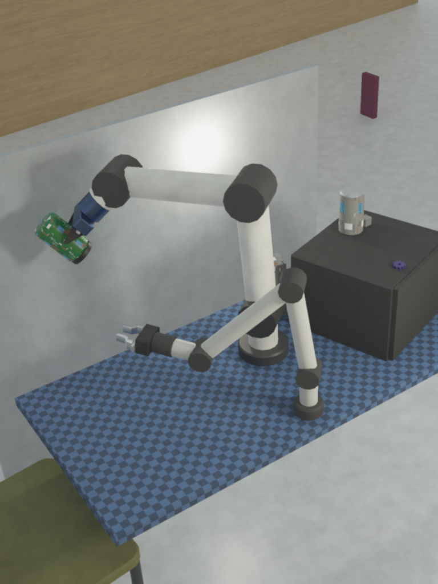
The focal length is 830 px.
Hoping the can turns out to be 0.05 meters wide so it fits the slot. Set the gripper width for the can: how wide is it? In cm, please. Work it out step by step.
Depth ≈ 222.6 cm
Edges: (339, 210), (363, 211)
Span in pixels = √((363 - 339)² + (211 - 210)²) = 24 px
Actual span = depth × span in pixels / focal length = 222.6 × 24 / 830 = 6.4 cm
